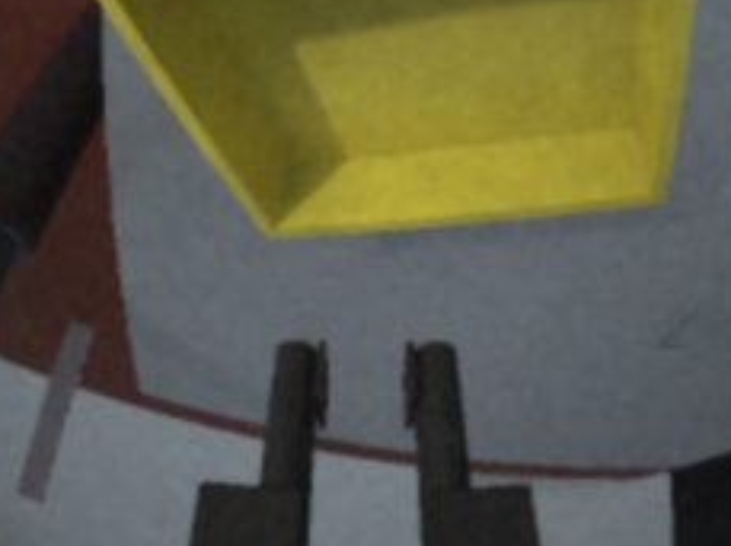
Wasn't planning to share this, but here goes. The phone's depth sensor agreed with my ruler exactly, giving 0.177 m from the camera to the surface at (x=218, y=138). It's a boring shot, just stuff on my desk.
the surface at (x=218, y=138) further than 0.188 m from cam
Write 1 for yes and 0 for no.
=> 0
